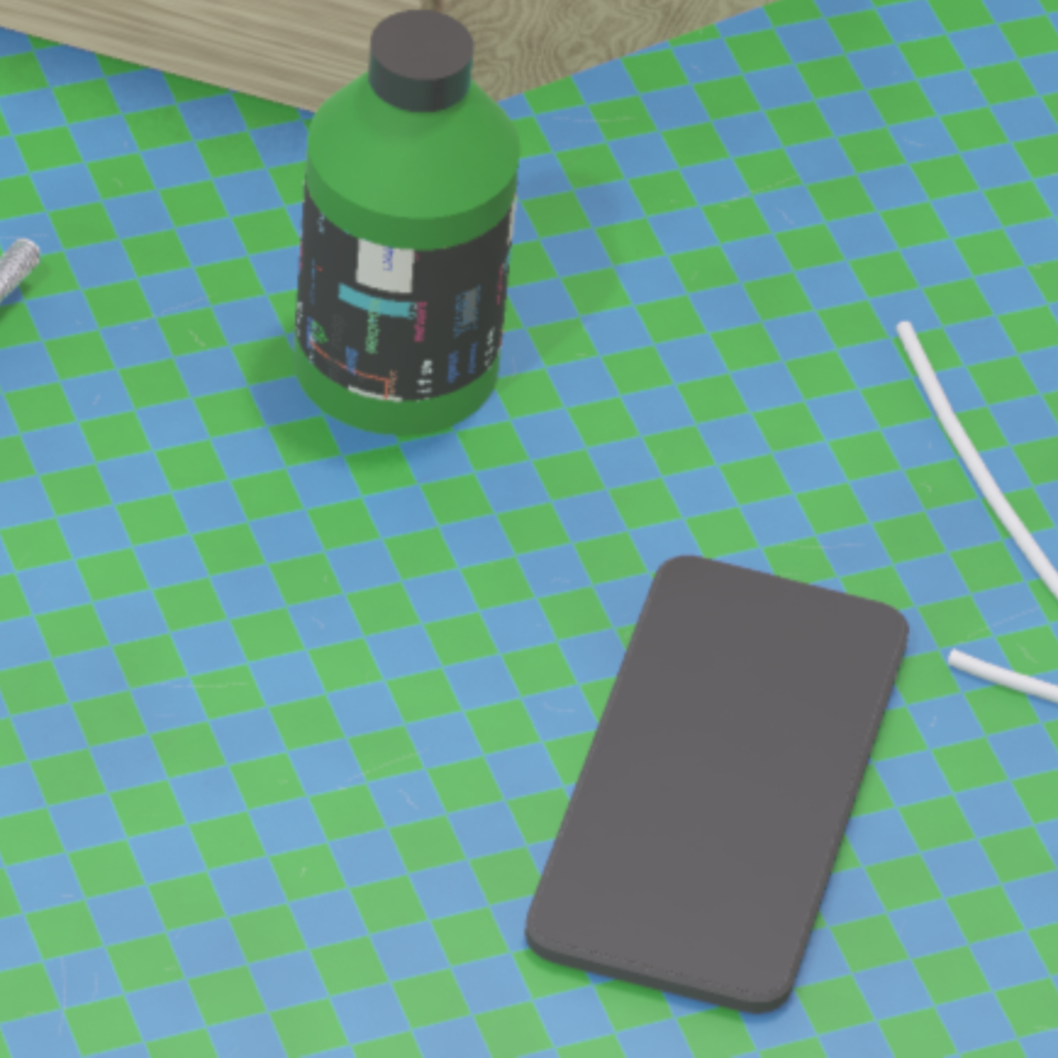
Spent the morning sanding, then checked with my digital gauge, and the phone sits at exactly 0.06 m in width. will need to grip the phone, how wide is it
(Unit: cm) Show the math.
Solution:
Physical size ≈ 6.0 cm (as stated)
Answer: 6.0 cm
